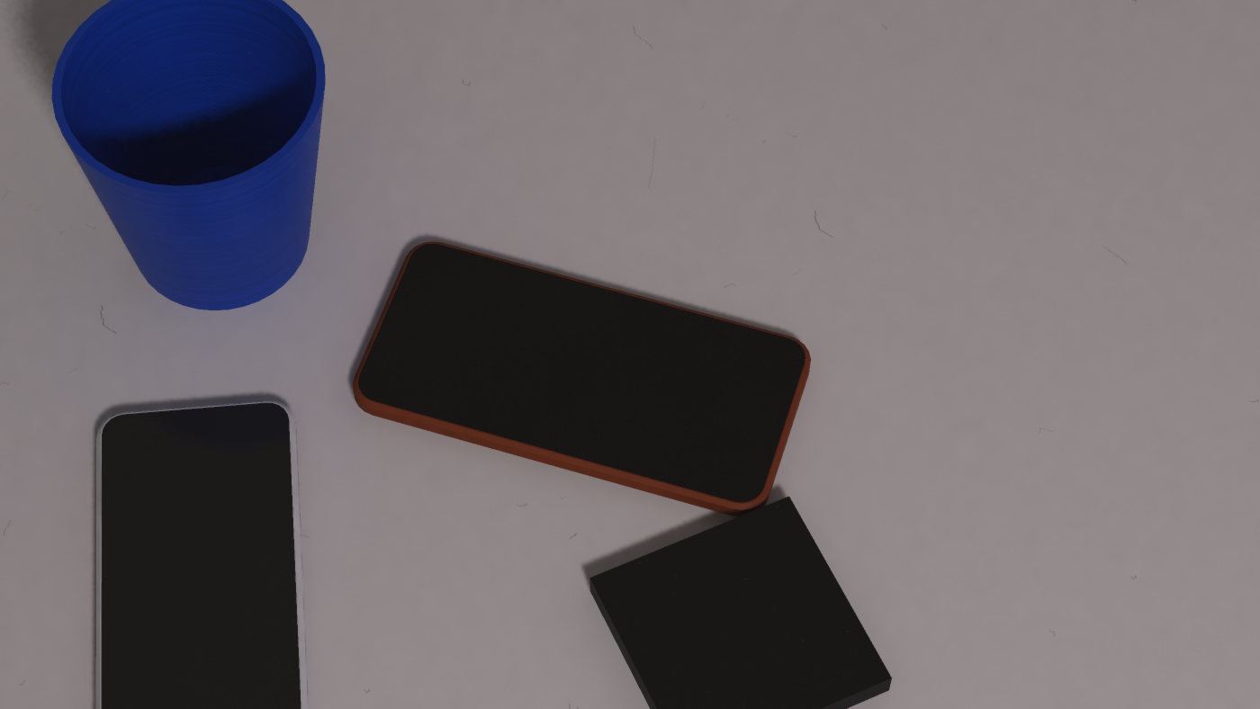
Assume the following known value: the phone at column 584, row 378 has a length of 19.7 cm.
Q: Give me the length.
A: 19.7 cm.
